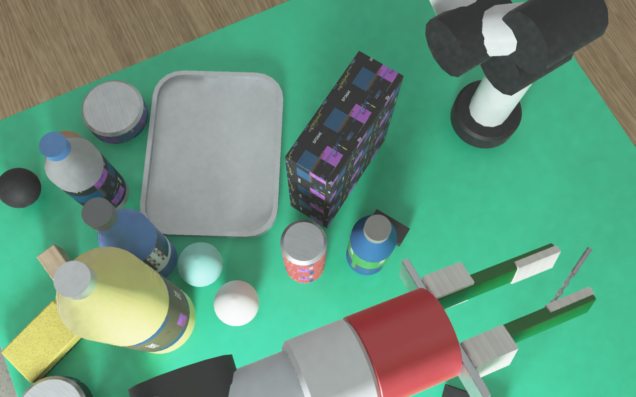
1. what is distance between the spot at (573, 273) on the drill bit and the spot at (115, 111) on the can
Close to 62.7 cm.
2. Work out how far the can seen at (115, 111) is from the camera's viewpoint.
The can seen at (115, 111) sits about 84.5 cm away.
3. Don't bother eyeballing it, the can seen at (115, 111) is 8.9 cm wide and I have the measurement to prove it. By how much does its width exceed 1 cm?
Going by the figure you gave, it's 7.9 cm.
